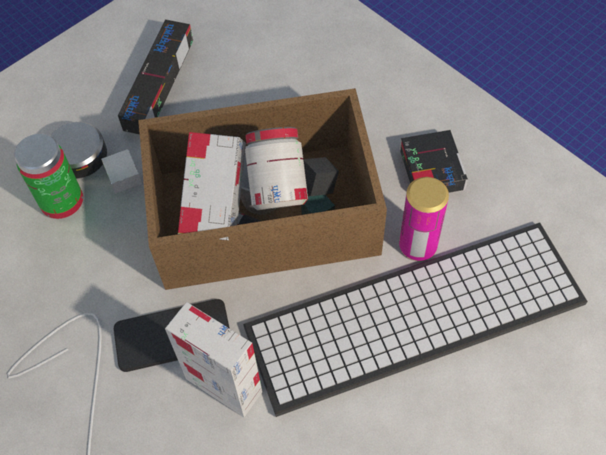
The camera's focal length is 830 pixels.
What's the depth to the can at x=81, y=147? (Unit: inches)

47.6 inches

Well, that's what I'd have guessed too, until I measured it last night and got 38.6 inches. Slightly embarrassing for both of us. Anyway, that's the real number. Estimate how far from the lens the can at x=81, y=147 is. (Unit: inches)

38.6 inches

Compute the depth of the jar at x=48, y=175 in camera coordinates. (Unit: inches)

35 inches

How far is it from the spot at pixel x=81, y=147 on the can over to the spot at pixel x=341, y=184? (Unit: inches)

12.2 inches

